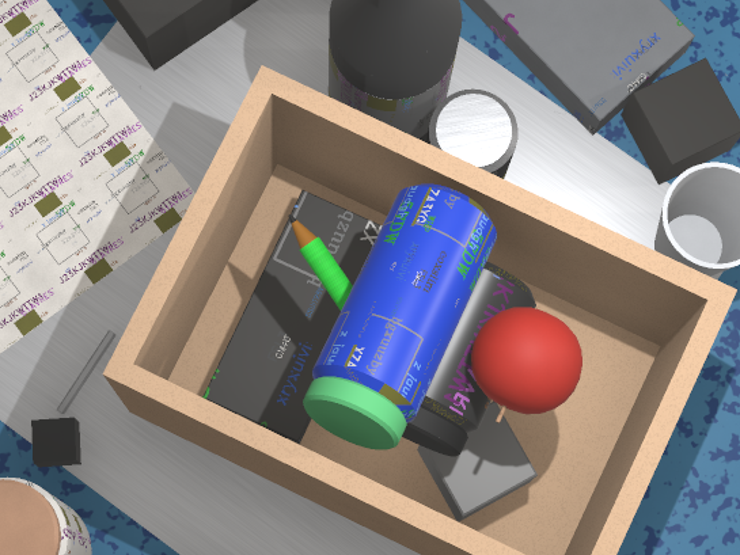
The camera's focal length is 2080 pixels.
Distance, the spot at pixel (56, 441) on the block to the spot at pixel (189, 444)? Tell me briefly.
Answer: Somewhere around 0.086 metres.
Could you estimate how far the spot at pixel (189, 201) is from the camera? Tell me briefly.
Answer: The camera is 1.353 metres from the spot at pixel (189, 201).
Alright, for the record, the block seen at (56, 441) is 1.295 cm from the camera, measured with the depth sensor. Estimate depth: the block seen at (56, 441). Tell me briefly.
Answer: I think there's been a mix-up: it looks like 1.295 metres, not 1.295 cm.
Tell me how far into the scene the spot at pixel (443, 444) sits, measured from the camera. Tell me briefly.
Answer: 1.216 metres, roughly.
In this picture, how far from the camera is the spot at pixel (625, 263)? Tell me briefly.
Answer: I'd say 1.186 metres.
